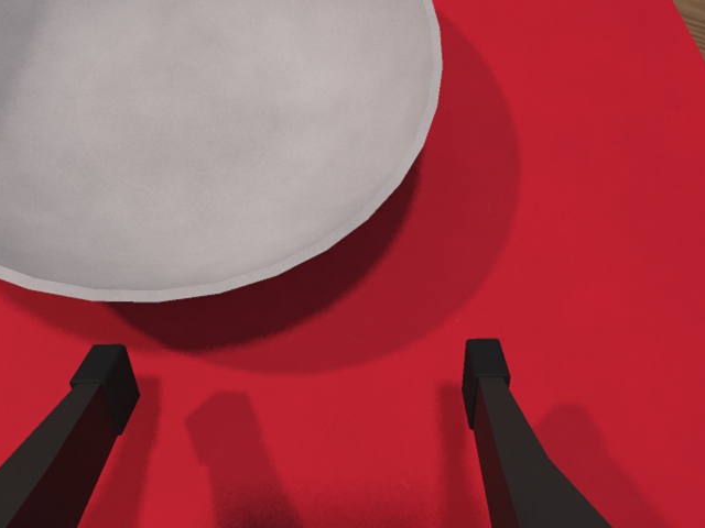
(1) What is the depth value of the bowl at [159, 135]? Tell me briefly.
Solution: 21.3 centimeters, roughly.
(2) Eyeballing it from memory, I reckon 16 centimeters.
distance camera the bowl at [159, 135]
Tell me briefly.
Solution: Estimated at 21.3 centimeters.
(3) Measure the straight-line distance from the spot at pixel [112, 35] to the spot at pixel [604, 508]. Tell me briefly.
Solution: Straight line: 24.7 centimeters.
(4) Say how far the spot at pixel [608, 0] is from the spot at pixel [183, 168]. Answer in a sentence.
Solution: They're about 21.3 centimeters apart.
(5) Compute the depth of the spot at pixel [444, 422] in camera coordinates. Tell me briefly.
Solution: Somewhere near 19.6 centimeters.
